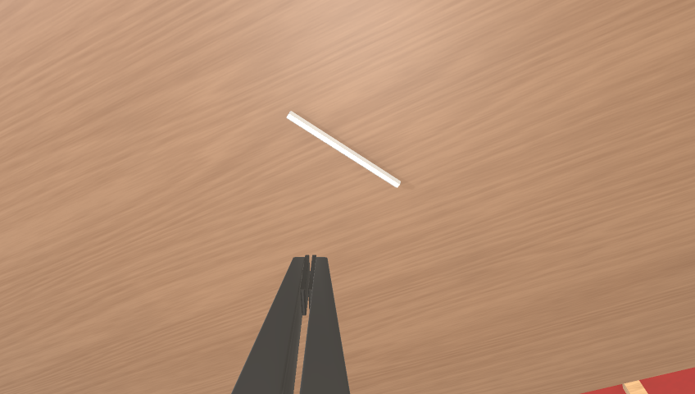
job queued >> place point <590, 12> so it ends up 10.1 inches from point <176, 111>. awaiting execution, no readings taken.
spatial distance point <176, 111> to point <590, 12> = 7.5 inches
